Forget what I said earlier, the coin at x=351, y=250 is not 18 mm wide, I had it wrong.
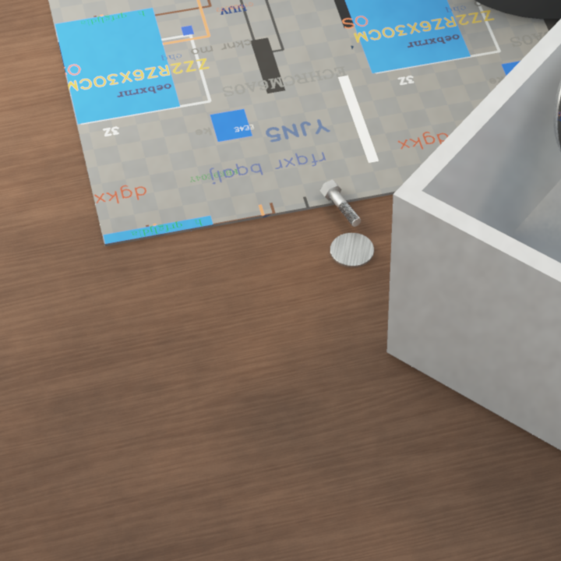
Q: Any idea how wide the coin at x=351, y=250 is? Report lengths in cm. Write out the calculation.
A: Depth ≈ 107.2 cm
Edge pixels: (330, 250), (373, 250)
Size in the image = 373 - 330 = 43 px
Focal length ≈ 1990 px
Real size = depth × size in the image / focal length = 107.2 × 43 / 1990 = 2.3 cm
